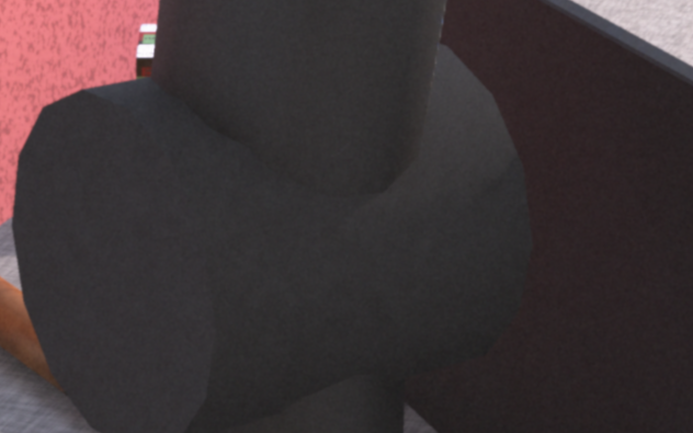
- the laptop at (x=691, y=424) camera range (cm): 89
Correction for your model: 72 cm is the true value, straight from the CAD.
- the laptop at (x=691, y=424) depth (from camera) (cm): 72
